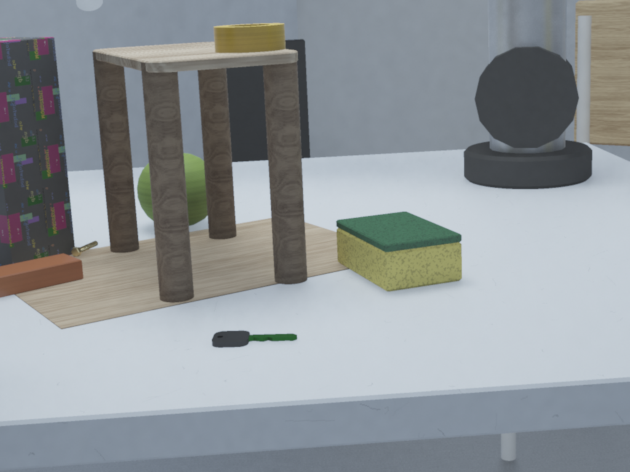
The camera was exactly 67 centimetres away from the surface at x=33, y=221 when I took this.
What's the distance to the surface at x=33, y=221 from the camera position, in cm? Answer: The surface at x=33, y=221 is at a depth of 67 centimetres.
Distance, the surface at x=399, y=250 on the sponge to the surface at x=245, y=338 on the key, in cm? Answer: The surface at x=399, y=250 on the sponge and the surface at x=245, y=338 on the key are 11.2 centimetres apart.
